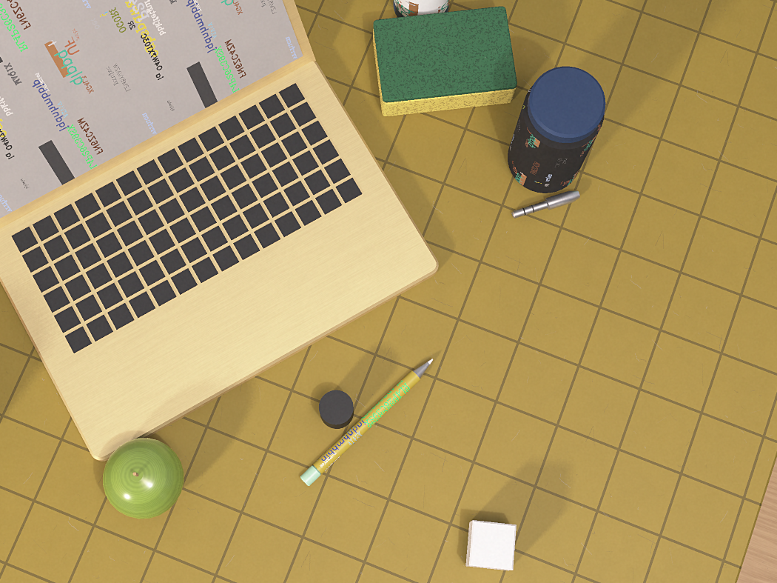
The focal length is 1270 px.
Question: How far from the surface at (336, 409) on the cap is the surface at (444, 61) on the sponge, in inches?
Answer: 11.6 in.

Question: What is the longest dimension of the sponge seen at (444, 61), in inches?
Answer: 4.4 in.

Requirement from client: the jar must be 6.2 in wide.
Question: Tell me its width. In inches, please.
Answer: 2.3 in.

